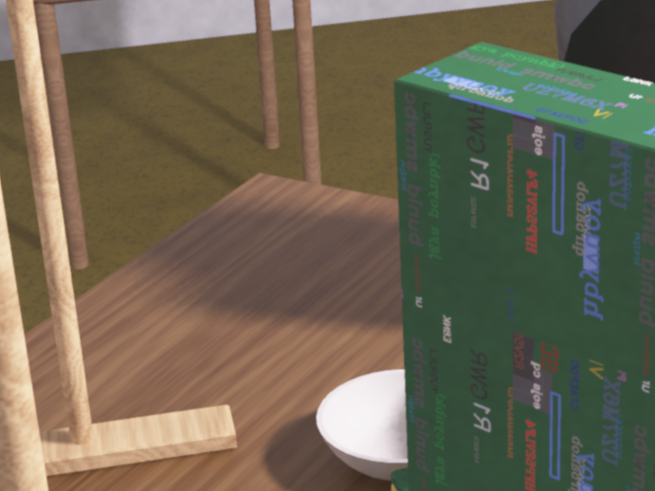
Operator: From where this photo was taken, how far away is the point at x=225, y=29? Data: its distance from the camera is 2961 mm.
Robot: 2961 mm
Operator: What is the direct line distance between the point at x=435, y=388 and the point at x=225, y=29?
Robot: 2492 mm
